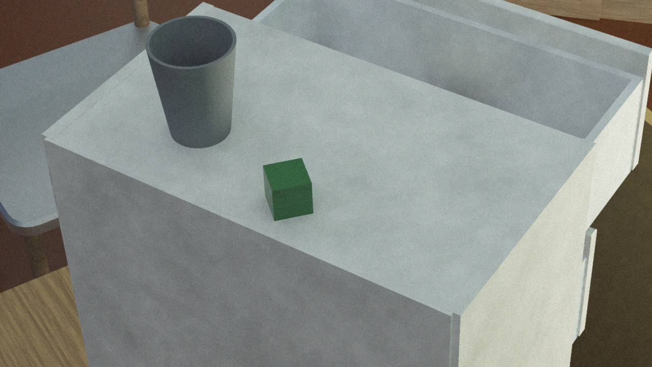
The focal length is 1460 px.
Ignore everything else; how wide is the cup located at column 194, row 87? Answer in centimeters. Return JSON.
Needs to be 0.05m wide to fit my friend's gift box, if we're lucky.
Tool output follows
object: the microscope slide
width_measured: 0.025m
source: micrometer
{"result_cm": 6.4}
